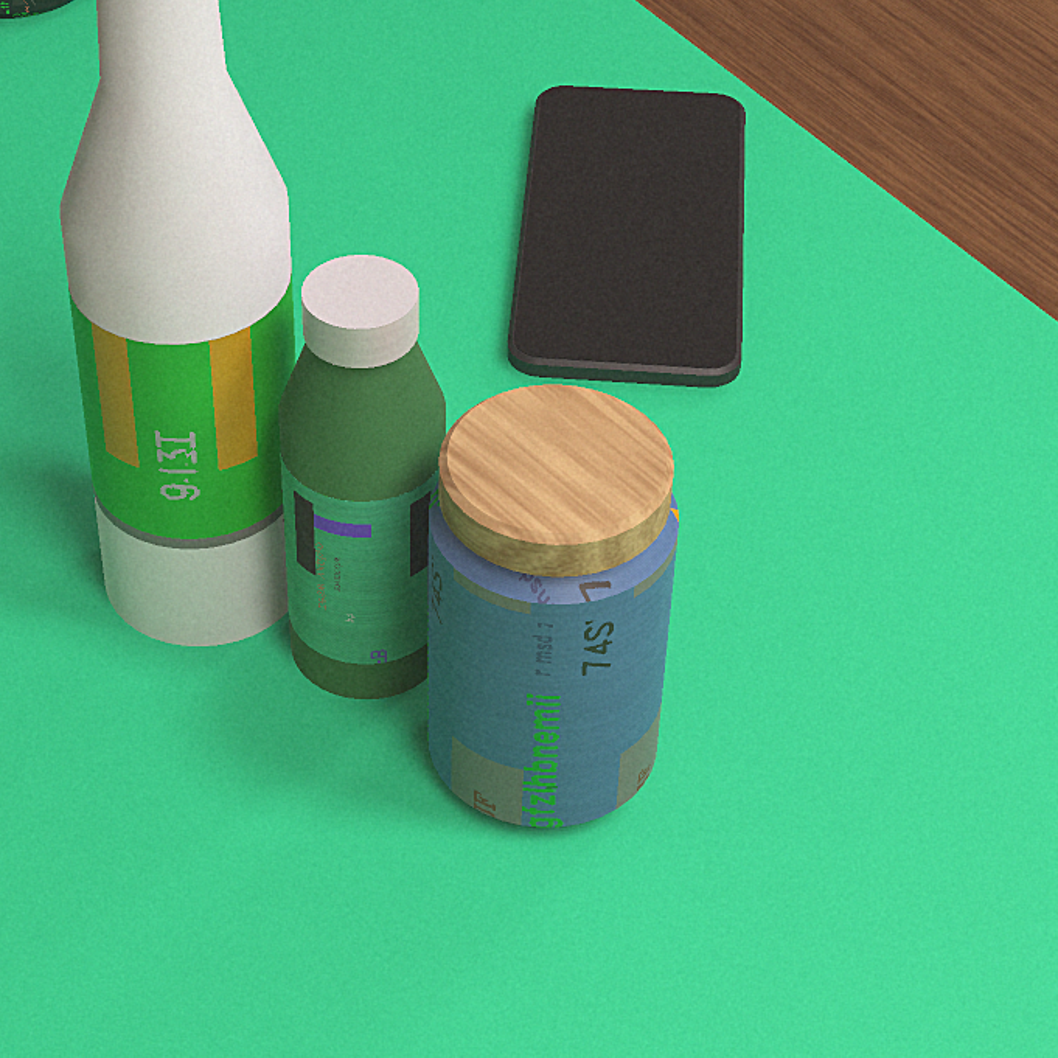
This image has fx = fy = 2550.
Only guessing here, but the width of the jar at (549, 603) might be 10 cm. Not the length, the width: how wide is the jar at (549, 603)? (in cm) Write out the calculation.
Distance from the camera ≈ 64.8 cm
Edges: (430, 604), (671, 606)
Apparent size = sqrt((671 - 430)^2 + (606 - 604)^2) = 241 px
True size = distance from the camera * apparent size / focal length = 64.8 * 241 / 2550 = 6.1 cm
